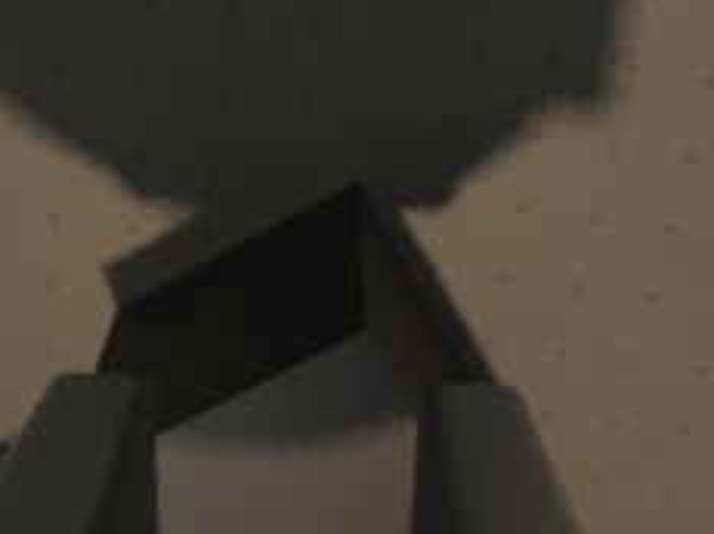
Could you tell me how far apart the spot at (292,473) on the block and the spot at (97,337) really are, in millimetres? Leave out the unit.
63
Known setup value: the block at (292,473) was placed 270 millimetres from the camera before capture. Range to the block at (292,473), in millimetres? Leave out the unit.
270
